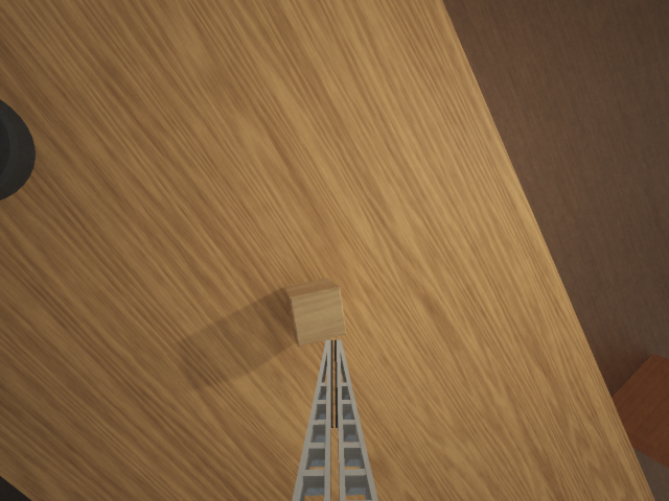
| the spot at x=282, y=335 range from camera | 29 cm |
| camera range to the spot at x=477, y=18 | 113 cm |
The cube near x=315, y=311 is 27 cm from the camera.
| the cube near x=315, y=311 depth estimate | 27 cm |
